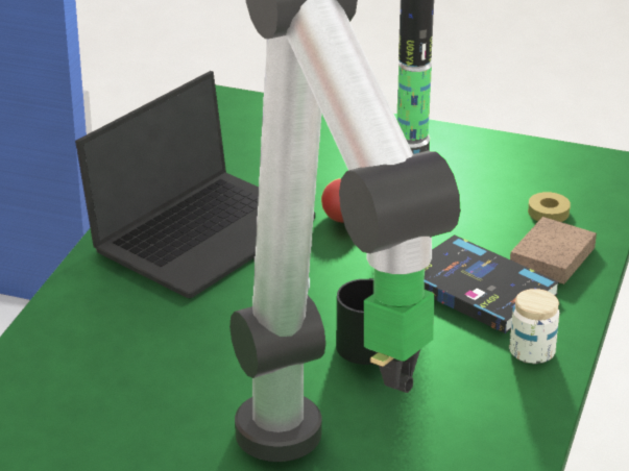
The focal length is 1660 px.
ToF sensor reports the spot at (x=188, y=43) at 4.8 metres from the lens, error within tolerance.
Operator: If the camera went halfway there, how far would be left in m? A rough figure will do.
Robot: 2.4 metres
